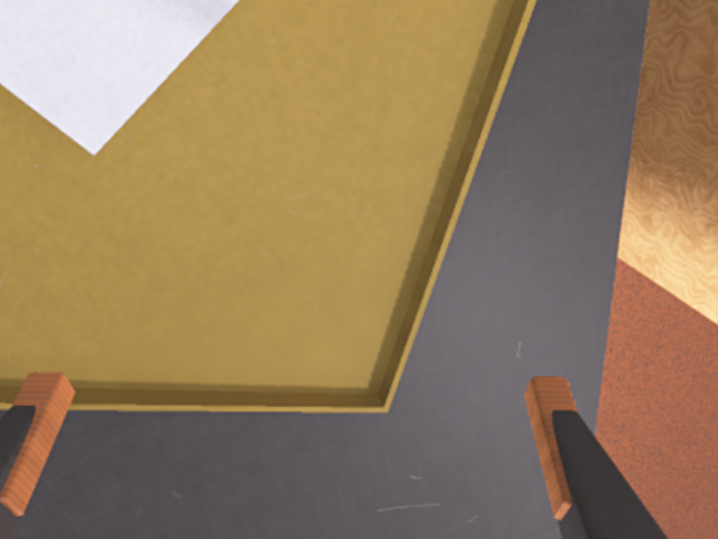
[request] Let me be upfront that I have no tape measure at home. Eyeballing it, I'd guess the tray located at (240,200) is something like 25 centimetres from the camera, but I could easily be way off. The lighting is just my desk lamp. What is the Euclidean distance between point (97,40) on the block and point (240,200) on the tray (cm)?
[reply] Approx. 6.8 centimetres.
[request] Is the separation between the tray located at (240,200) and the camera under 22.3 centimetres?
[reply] Yes.
